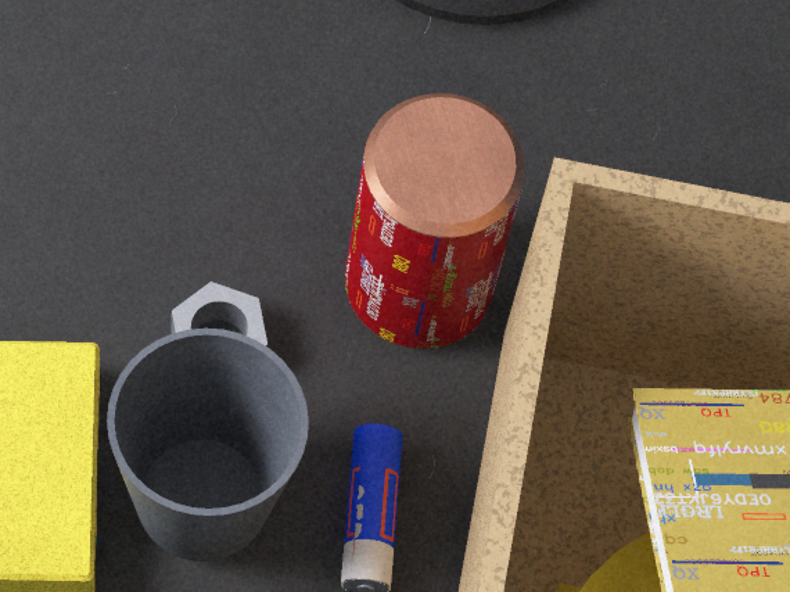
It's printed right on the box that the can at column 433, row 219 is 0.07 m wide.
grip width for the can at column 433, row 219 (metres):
0.07
